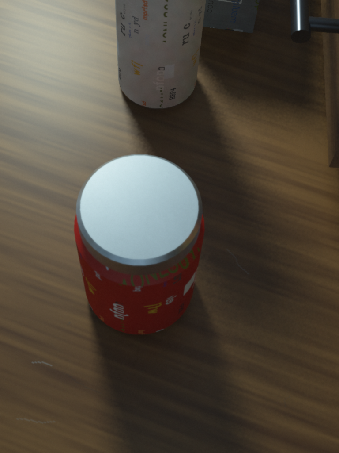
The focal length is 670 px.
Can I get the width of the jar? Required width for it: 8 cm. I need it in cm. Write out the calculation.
Depth ≈ 31.5 cm
Edge pixels: (76, 244), (201, 244)
Apparent span = 201 − 76 = 125 px
True span = depth × apparent span ÷ focal length = 31.5 × 125 ÷ 670 = 5.9 cm
